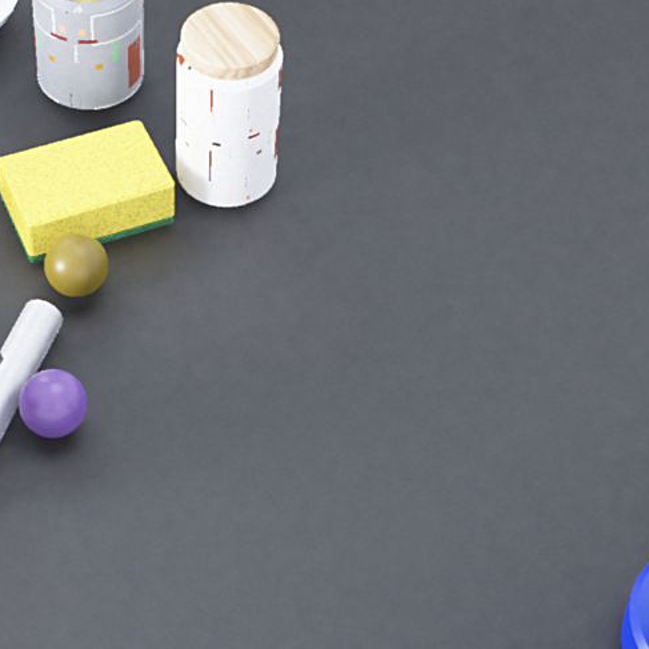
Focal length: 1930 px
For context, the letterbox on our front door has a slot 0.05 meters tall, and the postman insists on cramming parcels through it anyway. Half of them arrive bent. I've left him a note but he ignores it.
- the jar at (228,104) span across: 0.07 meters
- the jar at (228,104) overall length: 0.15 meters
